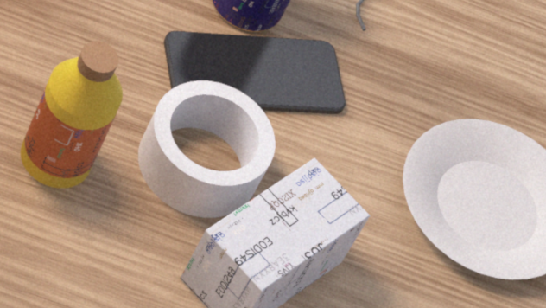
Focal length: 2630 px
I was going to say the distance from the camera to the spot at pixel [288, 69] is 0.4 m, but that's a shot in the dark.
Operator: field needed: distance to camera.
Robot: It's 2.3 m away.
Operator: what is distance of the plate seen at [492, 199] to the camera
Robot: I'd estimate 2.3 m.
